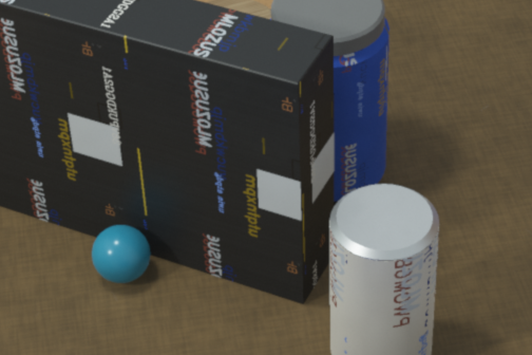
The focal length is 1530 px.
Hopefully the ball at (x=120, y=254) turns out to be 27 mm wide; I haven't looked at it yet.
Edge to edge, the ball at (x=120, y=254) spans 38 mm.
